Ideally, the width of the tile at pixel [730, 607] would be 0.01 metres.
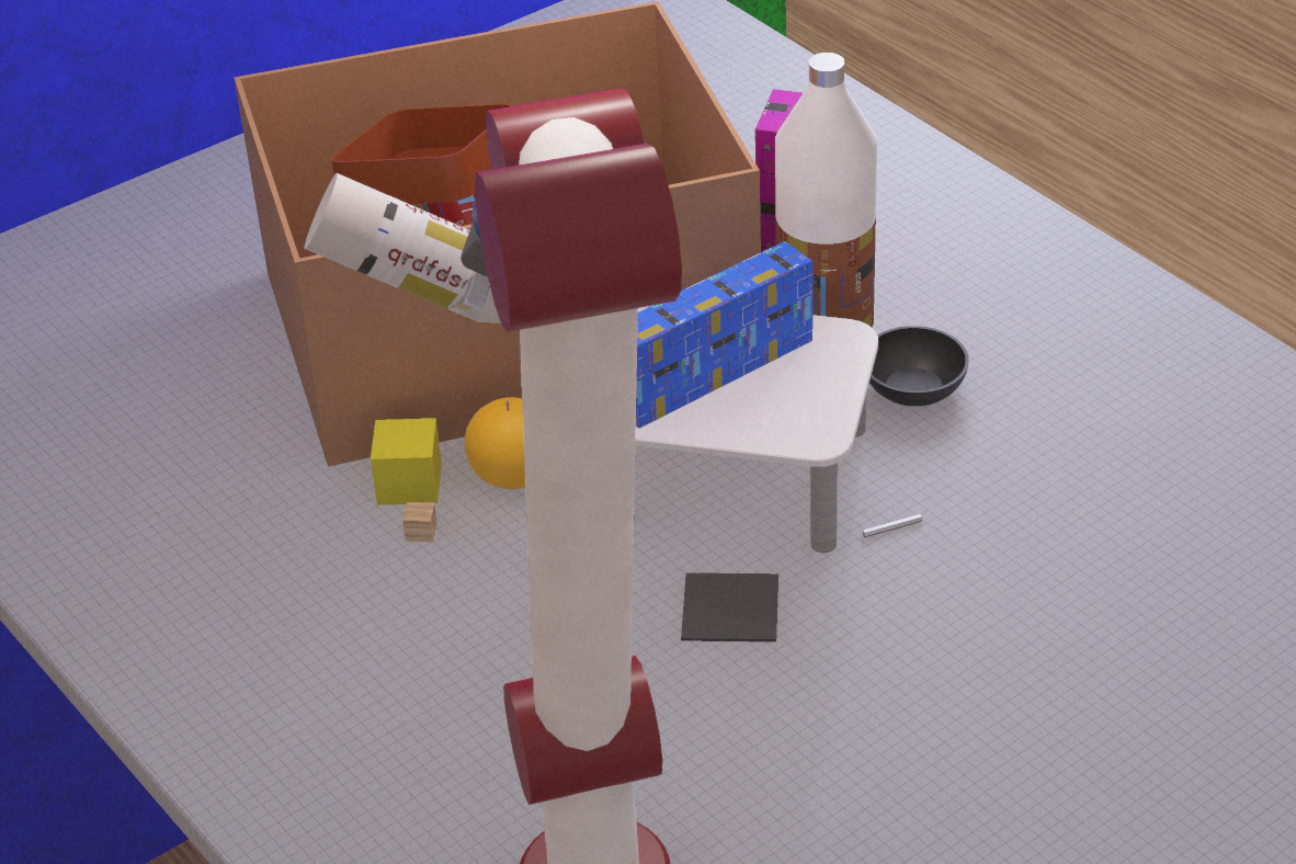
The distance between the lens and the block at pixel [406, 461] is 2.13 metres.
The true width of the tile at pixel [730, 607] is 0.08 metres.
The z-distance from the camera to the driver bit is 2.12 metres.
